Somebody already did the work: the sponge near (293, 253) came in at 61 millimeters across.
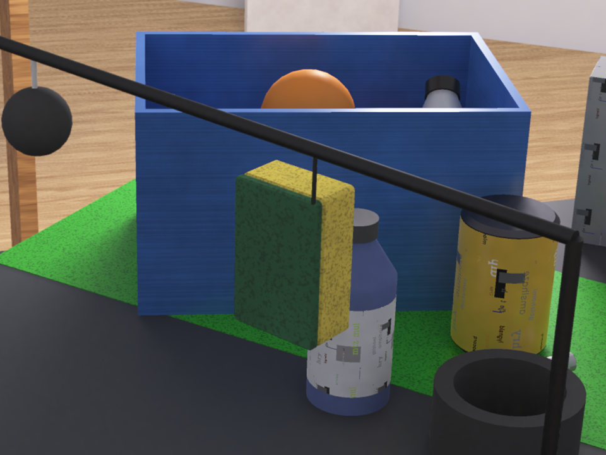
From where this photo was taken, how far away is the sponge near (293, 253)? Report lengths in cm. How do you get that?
Physical span = 6.1 cm (given)
Opposite edges: (234, 252), (350, 257)
Span in the image = sqrt((350 - 234)**2 + (257 - 252)**2) = 116 px
Focal length ~ 1480 px
Depth = focal length * physical span / span in the image = 1480 * 6.1 / 116 = 77.8 cm
